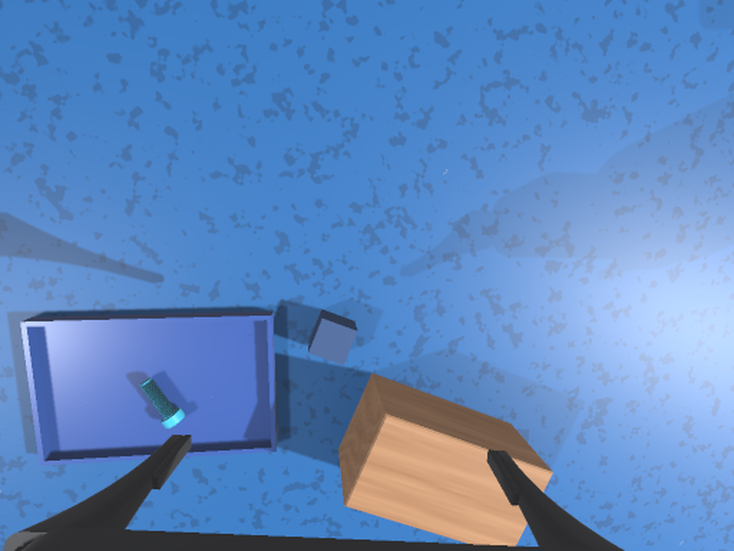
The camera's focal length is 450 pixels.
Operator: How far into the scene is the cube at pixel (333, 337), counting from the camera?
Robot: 0.25 m
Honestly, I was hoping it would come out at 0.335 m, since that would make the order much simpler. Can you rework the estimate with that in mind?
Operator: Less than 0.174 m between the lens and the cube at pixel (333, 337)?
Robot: no
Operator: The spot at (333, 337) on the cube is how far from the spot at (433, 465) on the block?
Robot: 0.085 m
